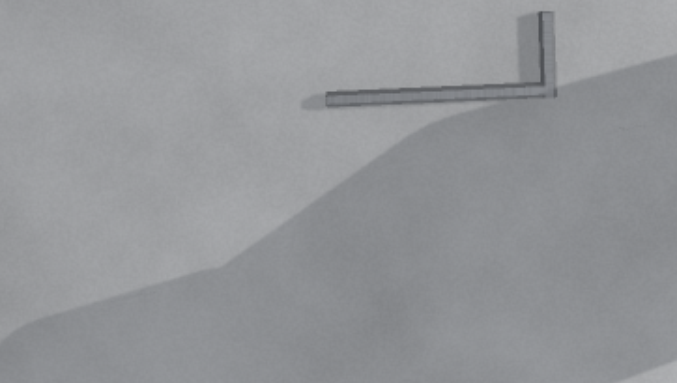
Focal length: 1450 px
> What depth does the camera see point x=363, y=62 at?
346 mm
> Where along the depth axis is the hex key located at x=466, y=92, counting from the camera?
342 mm
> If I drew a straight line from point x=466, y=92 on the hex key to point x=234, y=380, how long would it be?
91 mm
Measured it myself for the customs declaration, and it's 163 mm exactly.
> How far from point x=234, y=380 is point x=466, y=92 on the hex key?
163 mm
